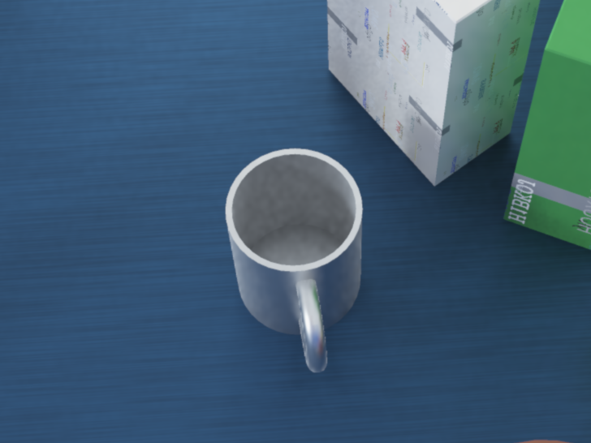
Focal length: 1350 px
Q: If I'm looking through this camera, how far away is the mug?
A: 74.8 cm
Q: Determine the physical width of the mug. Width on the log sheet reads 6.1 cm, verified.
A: 6.1 cm
